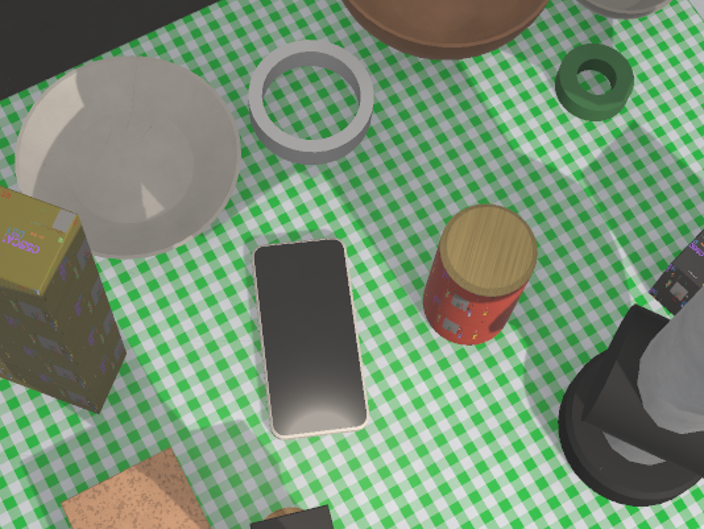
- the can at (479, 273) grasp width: 0.064 m.
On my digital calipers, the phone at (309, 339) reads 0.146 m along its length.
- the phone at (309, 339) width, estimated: 0.07 m.
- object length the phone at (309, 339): 0.146 m.
